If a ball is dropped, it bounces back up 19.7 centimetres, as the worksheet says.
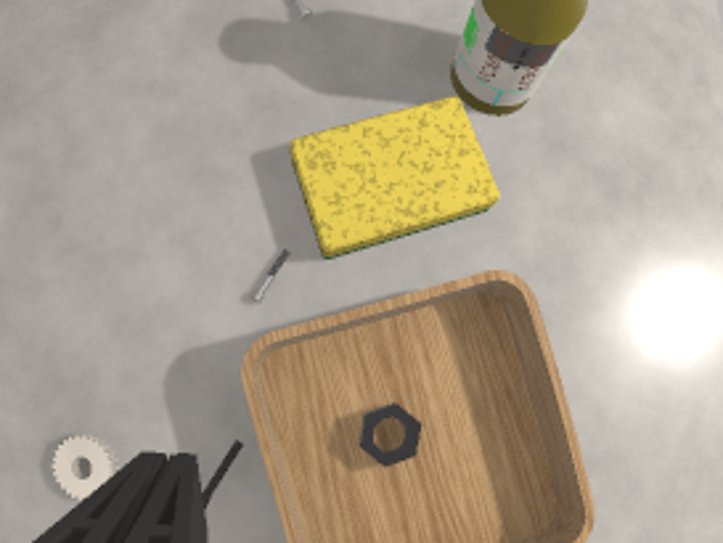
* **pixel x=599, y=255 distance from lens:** 37.5 centimetres.
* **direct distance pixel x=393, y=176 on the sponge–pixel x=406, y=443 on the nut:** 15.5 centimetres.
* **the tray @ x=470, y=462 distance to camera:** 34 centimetres.
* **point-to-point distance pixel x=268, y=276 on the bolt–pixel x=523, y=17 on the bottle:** 20.7 centimetres.
